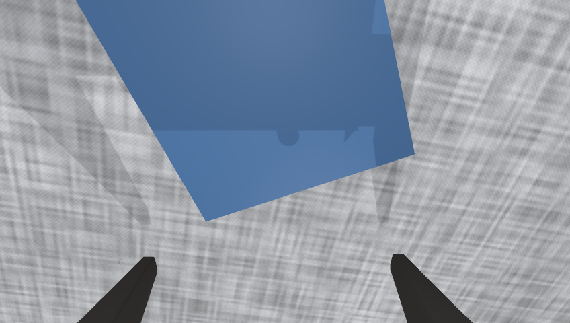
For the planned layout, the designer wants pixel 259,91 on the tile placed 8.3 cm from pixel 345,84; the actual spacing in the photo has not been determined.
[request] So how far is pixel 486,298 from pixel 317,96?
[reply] about 10.5 cm
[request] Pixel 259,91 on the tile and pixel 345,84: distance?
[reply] about 2 cm
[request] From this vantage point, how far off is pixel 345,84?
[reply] about 7.4 cm
